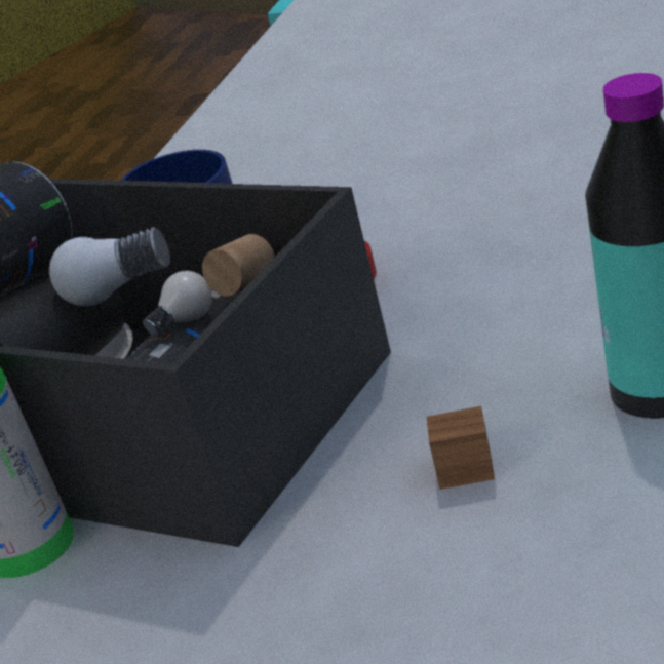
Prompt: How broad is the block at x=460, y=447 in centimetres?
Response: 3.2

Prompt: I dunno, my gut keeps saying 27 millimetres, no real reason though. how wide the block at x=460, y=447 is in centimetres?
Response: 3.2

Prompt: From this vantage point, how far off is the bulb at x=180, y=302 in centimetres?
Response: 82.8

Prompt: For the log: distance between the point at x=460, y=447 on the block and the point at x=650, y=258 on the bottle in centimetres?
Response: 14.4

